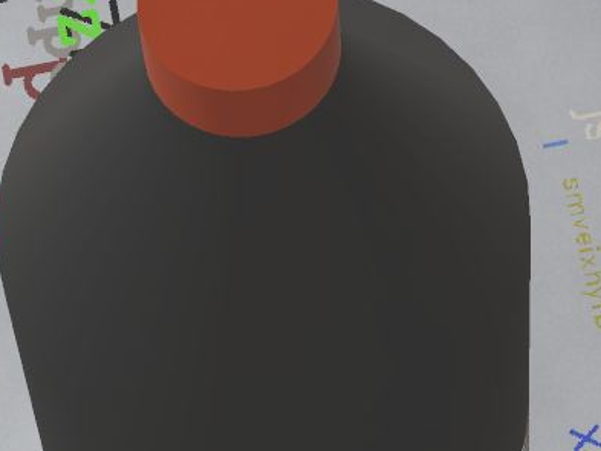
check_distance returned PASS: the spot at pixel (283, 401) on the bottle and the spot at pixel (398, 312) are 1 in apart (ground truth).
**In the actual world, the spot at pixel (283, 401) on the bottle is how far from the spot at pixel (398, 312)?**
1 in

